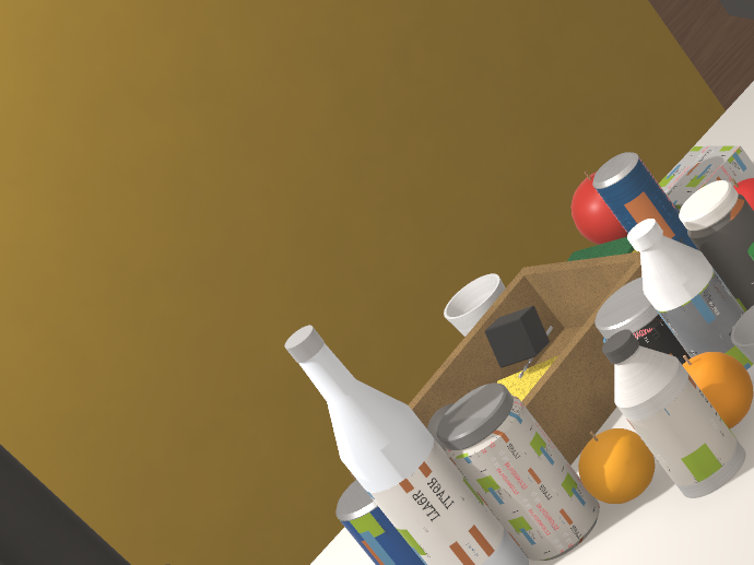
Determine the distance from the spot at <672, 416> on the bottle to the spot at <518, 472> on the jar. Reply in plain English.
I'd say 0.16 m.

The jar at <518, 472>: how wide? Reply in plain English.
I'd put it at 0.08 m.

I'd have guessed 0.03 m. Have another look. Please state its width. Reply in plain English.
I'd put it at 0.08 m.

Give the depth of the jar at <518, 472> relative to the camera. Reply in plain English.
Close to 2.85 m.

